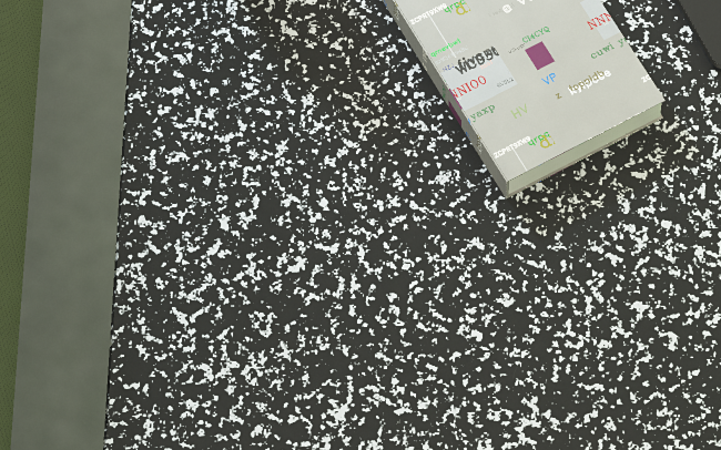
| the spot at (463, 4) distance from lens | 2.9 m |
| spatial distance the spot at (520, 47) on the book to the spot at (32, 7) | 0.8 m |
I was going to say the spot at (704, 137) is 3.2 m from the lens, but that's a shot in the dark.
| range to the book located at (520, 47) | 2.9 m |
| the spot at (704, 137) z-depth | 2.9 m |
